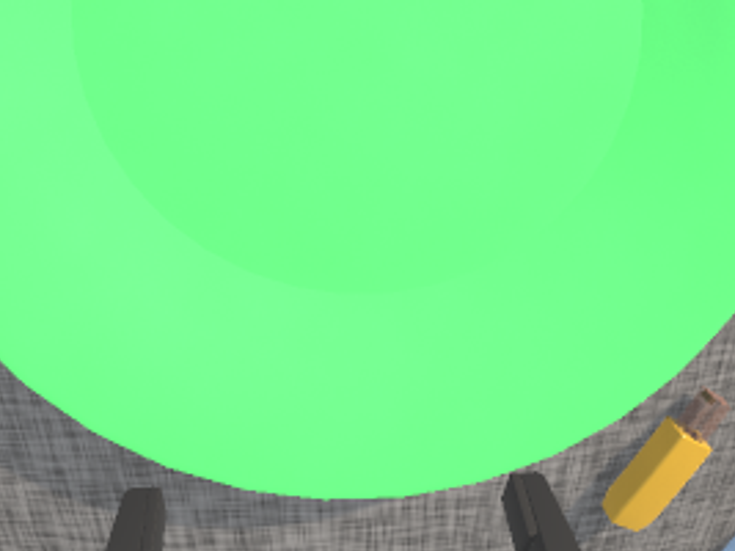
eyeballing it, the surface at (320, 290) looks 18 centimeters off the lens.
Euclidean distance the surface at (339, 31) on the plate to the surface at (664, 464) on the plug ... 16.5 centimeters.
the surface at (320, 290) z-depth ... 17.3 centimeters.
